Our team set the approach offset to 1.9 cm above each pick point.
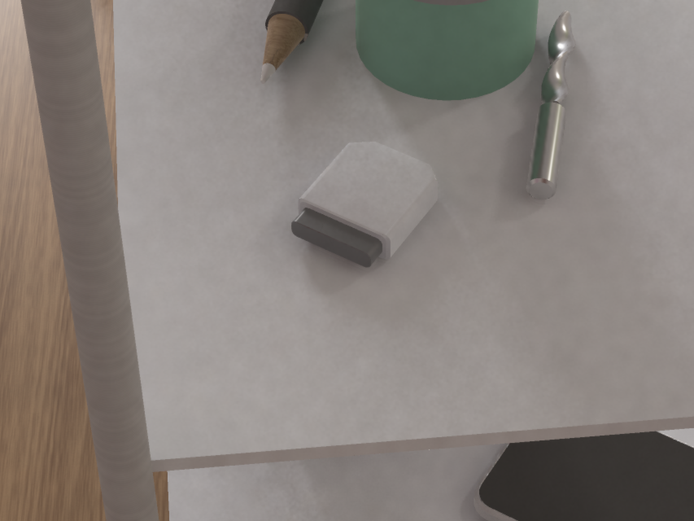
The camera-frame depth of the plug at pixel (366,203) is 60.9 cm.
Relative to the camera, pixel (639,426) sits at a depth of 56.7 cm.
